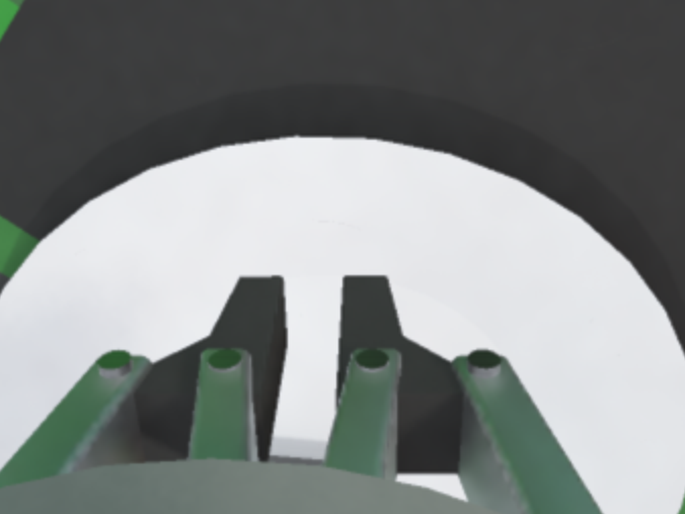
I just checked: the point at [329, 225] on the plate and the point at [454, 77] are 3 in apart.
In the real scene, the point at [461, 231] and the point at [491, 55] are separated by 2.7 in, point to point.
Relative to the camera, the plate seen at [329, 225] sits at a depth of 12.3 in.
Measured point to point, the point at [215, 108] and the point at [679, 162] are 7.4 in apart.
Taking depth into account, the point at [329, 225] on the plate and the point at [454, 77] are 3 in apart.
